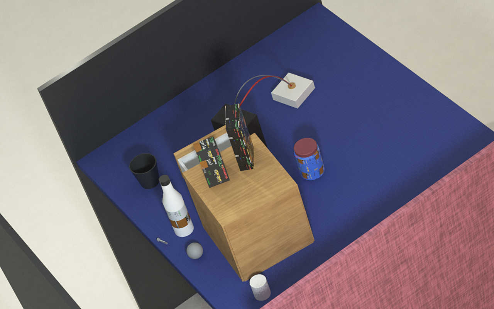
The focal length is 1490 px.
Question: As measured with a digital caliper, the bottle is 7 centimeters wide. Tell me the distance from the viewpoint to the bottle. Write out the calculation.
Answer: Actual span = 7.0 cm, as given
Edge pixels: (165, 209), (183, 201)
Span in pixels = √((183 - 165)² + (209 - 201)²) = 20 px
Depth = focal length × actual span / span in pixels = 1490 × 7.0 / 20 = 521.5 cm
